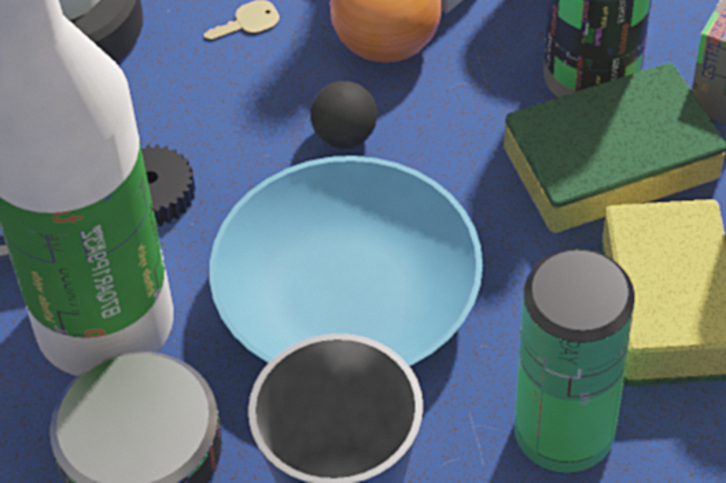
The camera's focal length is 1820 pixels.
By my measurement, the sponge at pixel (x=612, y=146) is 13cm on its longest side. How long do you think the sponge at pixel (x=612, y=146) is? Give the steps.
Actual size ≈ 13.0 cm (your figure)
There's nothing to calculate: the length is 13.0 cm.
